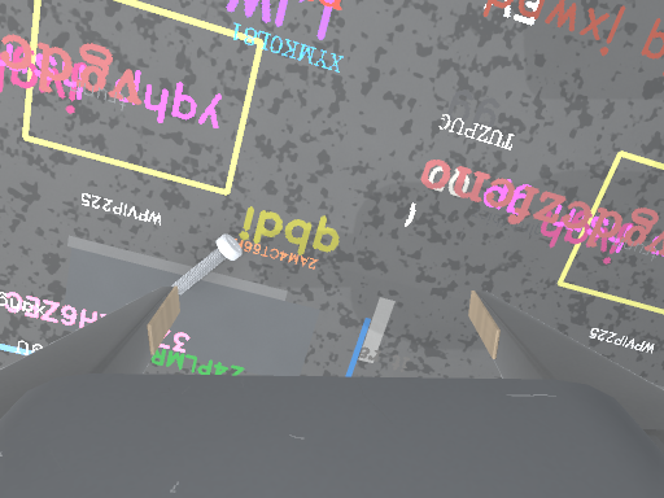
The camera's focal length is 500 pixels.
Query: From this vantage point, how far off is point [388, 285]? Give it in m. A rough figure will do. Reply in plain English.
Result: Measured from the camera, point [388, 285] is 0.22 meters away.
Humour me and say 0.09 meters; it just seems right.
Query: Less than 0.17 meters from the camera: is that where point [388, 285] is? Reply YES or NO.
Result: NO
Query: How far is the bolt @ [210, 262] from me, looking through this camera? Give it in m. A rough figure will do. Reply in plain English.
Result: The bolt @ [210, 262] has a depth from the camera of 0.21 meters.
